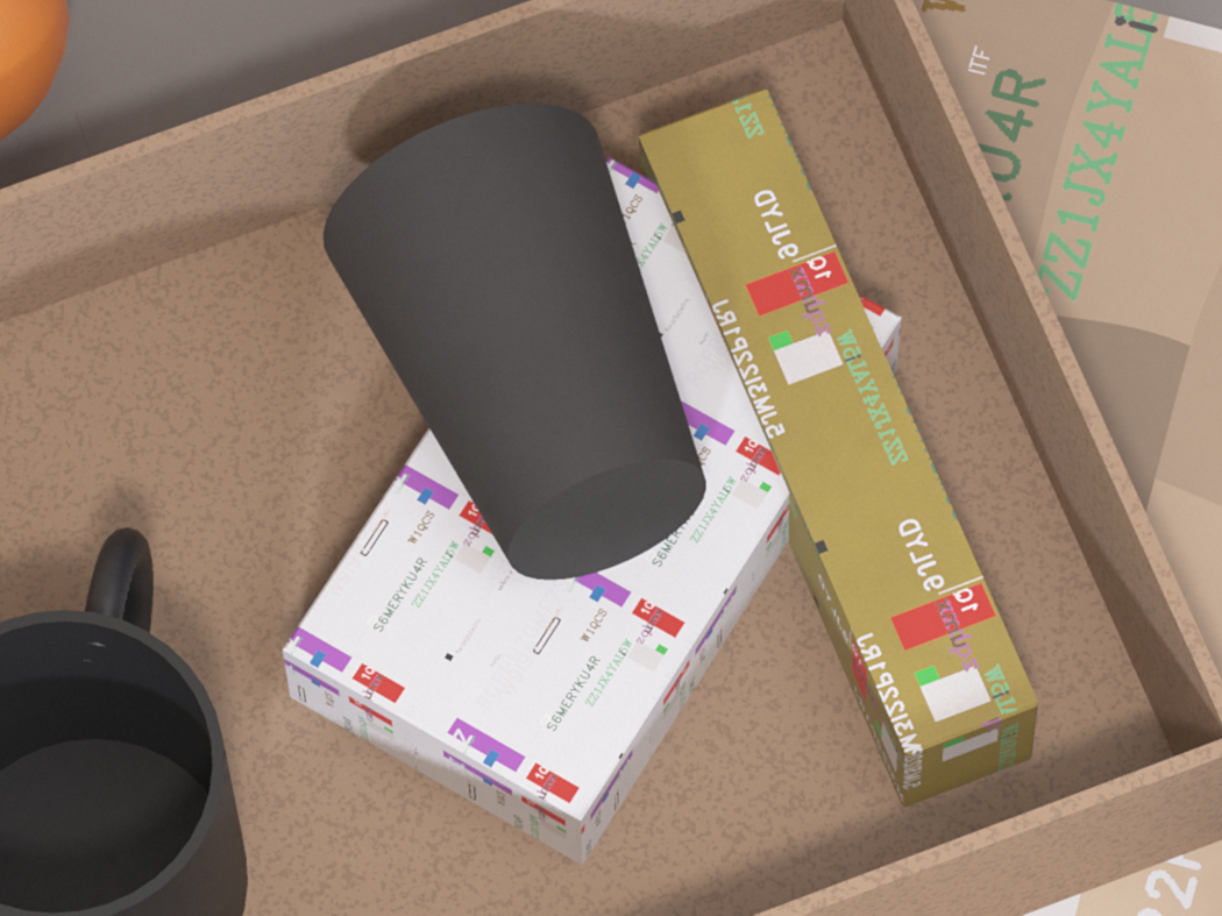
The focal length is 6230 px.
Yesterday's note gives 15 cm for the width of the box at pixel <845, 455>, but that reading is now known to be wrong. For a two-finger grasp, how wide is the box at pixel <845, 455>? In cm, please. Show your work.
Distance from the camera: about 162.4 cm
Endpoints: (780, 470), (910, 414)
Span in pixels = sqrt((910 - 780)^2 + (470 - 414)^2) = 142 px
Physical span = distance from the camera * span in pixels / focal length = 162.4 * 142 / 6230 = 3.7 cm
